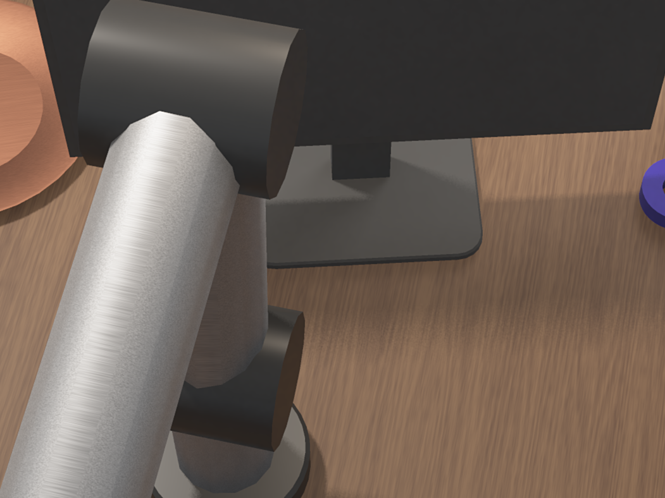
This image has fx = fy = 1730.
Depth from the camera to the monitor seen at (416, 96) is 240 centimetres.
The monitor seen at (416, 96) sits 240 centimetres from the camera.
